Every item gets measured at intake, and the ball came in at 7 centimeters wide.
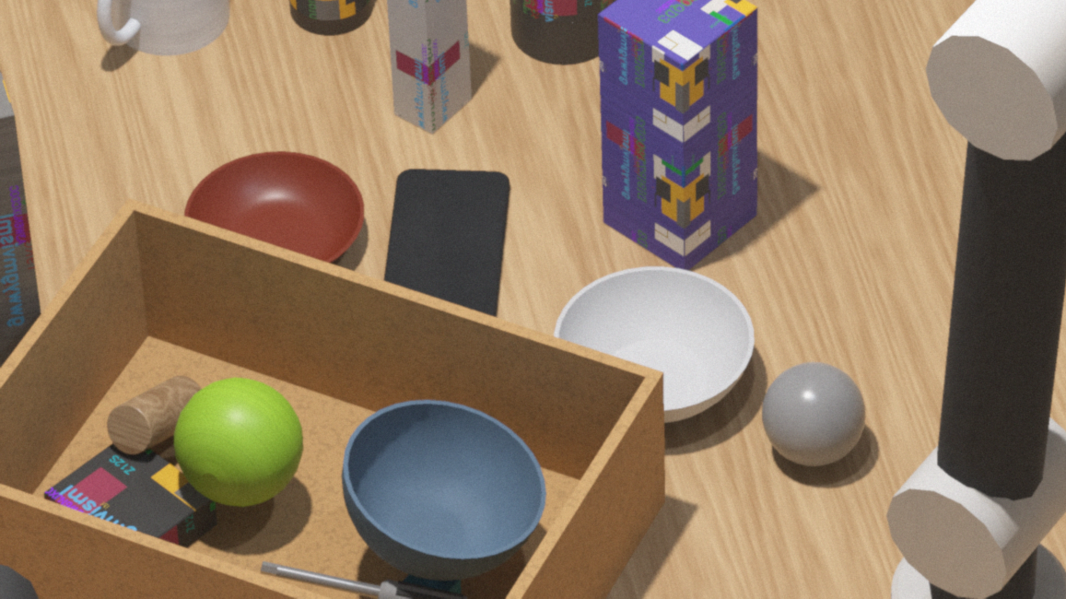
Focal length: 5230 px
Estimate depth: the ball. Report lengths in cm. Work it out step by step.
True size = 7.0 cm (your figure)
Endpoints: (762, 414), (864, 414)
Size in the image = 864 − 762 = 102 px
Distance = focal length × true size / size in the image = 5230 × 7.0 / 102 = 358.9 cm
